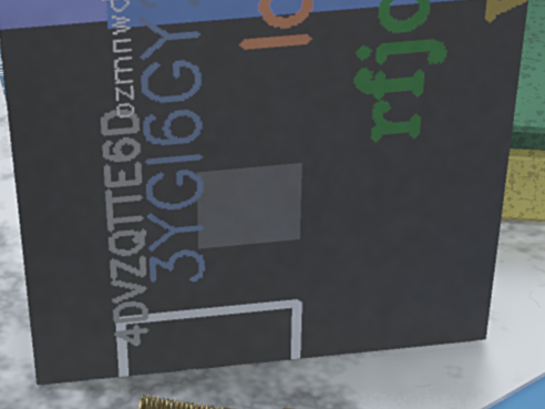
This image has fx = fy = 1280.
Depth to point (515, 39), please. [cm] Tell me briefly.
Roughly 23.4 centimeters from the viewpoint.
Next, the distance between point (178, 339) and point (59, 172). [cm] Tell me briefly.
Somewhere around 4.6 centimeters.
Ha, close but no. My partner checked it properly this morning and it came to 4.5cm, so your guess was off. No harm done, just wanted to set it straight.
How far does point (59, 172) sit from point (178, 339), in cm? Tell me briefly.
4.5 centimeters
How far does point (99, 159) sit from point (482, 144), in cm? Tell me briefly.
7 centimeters
